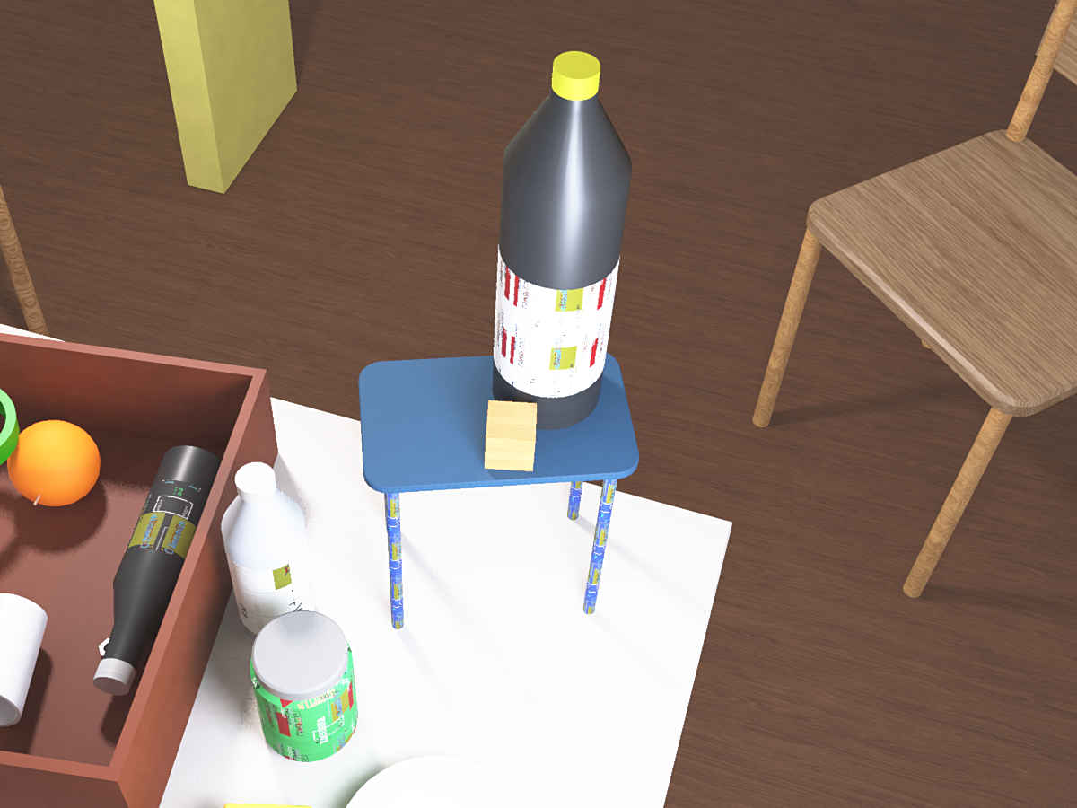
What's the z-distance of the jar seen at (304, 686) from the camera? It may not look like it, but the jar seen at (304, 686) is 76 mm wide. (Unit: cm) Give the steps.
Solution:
Physical span = 7.6 cm (your figure)
Opposite edges: (254, 692), (354, 680)
Span in the image = √((354 - 254)² + (692 - 680)²) = 101 px
Focal length ≈ 1320 px
Distance from the camera = focal length × physical span / span in the image = 1320 × 7.6 / 101 = 99.3 cm
